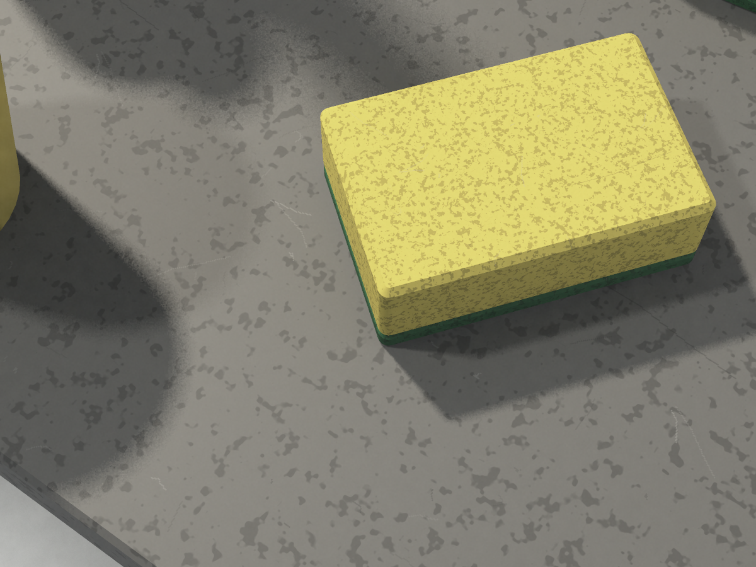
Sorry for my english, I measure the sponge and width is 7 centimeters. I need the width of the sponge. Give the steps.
Actual size = 7.0 cm (as stated)
Answer: 7.0 cm
